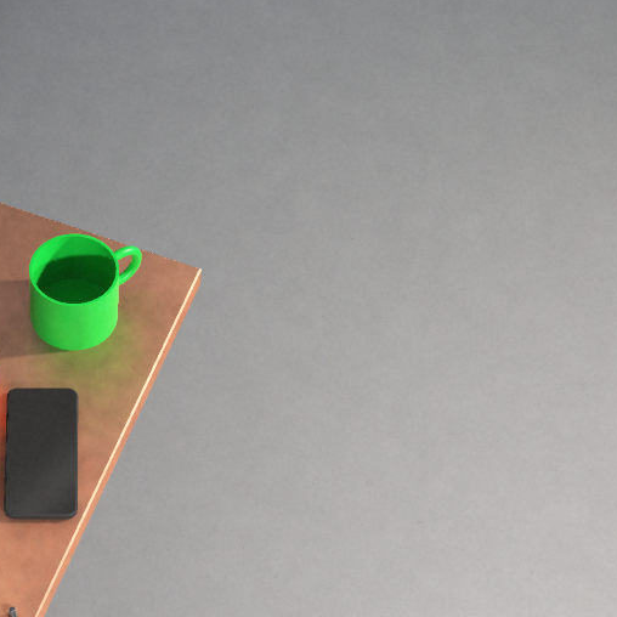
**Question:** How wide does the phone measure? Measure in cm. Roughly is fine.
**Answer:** 7 cm

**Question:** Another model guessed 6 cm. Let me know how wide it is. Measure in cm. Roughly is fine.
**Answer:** 7 cm

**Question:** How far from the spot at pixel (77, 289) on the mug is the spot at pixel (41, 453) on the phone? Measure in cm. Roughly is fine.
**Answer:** 21 cm

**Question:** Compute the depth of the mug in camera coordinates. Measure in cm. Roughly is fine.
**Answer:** 228 cm

